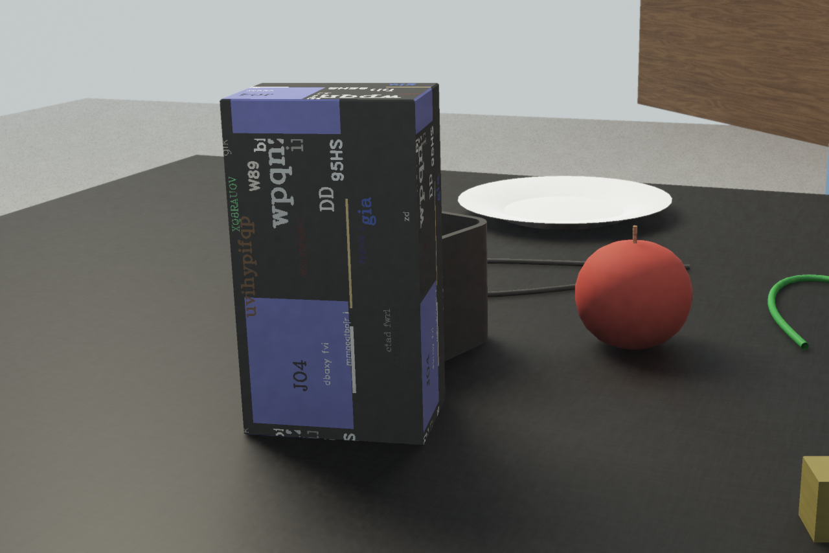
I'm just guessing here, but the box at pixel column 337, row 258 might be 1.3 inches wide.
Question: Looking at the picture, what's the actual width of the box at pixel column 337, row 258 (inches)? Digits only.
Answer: 4.1

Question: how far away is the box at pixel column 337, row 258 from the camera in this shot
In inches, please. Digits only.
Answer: 21.8

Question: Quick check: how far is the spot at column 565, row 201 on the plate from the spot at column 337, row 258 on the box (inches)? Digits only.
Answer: 20.9

